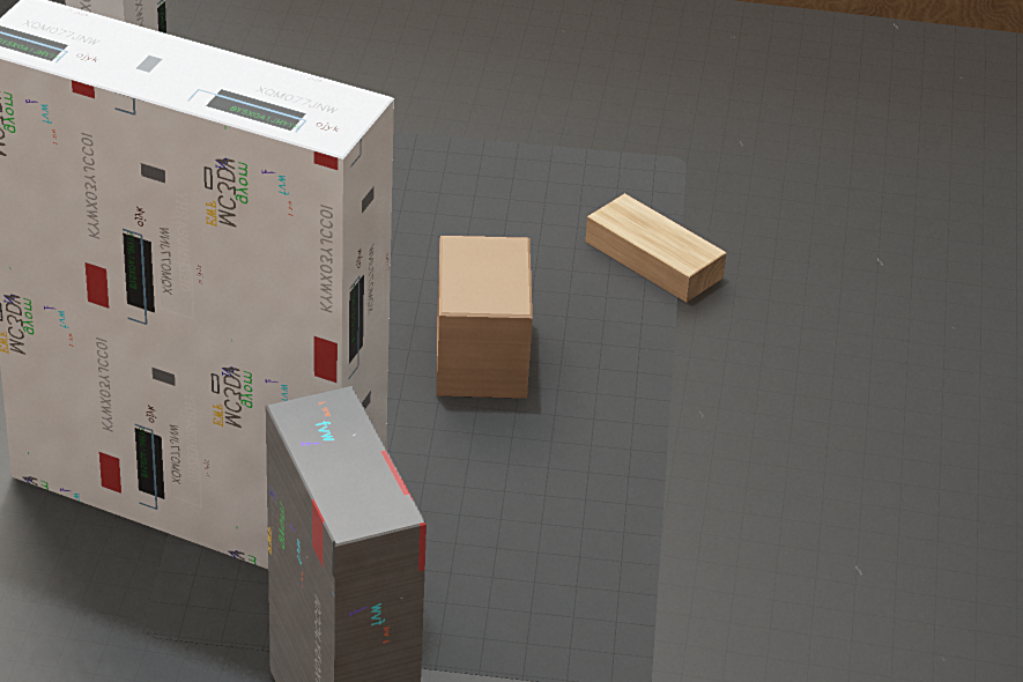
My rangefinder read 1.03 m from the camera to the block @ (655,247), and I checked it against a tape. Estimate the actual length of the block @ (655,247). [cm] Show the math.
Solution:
Depth ≈ 103.0 cm (your figure)
Edge pixels: (596, 211), (715, 283)
Size in the image = √((715 − 596)² + (283 − 211)²) = 139 px
Focal length ≈ 2520 px
Real size = depth × size in the image / focal length = 103.0 × 139 / 2520 = 5.7 cm
